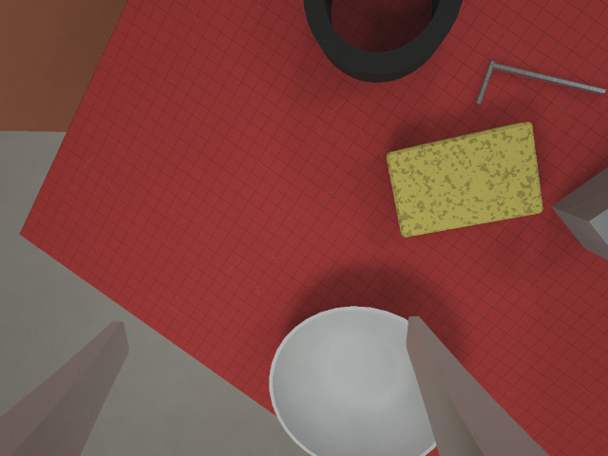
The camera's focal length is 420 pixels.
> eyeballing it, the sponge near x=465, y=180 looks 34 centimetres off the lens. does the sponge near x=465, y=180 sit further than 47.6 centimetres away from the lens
Nope.
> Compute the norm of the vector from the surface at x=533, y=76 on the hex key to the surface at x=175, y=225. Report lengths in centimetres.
31.7 centimetres.
